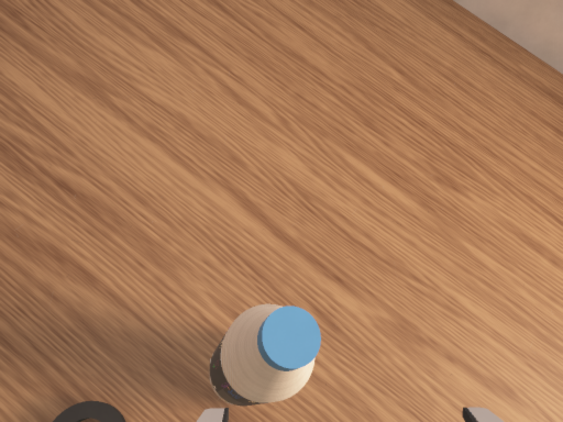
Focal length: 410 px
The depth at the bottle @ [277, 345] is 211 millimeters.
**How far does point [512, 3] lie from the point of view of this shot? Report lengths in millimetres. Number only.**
664

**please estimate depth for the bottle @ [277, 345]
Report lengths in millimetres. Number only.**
211

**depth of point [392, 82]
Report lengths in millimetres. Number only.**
584

